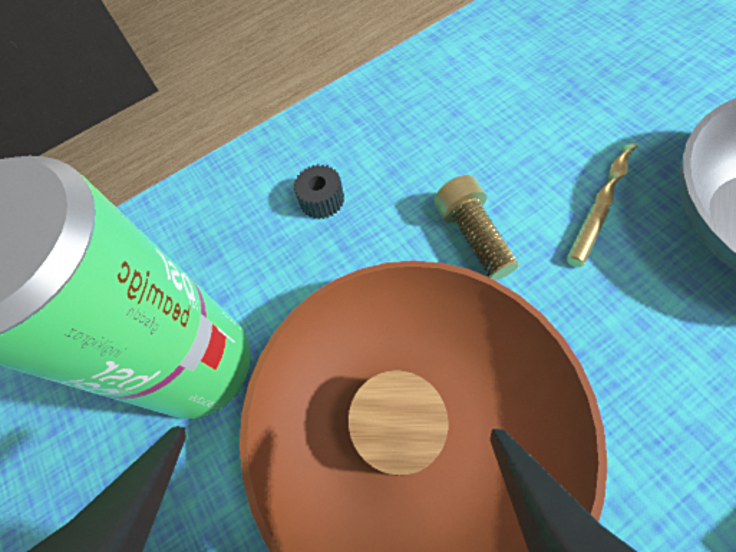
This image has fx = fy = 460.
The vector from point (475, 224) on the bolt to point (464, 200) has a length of 14 mm.
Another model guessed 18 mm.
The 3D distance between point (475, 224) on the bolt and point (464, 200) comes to 14 mm.
